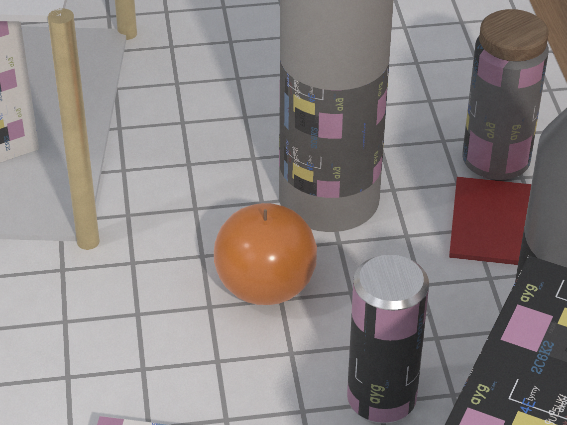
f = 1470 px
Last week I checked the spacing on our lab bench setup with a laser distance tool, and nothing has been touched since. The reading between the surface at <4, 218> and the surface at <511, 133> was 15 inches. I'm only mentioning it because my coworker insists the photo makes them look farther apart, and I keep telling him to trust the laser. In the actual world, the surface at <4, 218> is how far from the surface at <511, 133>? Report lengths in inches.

15 inches

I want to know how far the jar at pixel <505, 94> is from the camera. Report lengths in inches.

About 41.8 inches

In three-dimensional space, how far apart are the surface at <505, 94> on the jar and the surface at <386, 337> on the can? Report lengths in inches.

About 10 inches

